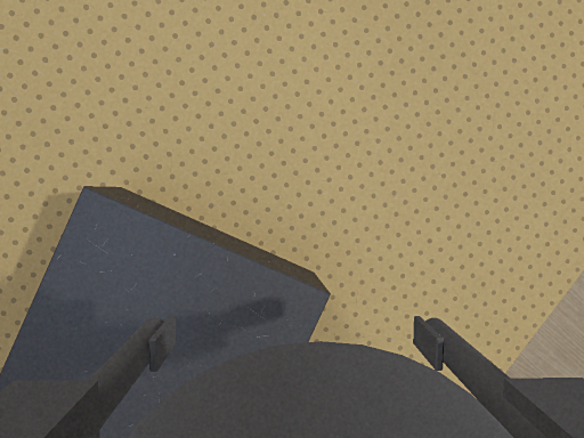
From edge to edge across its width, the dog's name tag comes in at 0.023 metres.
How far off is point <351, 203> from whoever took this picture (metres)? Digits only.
0.289
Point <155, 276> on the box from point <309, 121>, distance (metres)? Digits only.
0.145
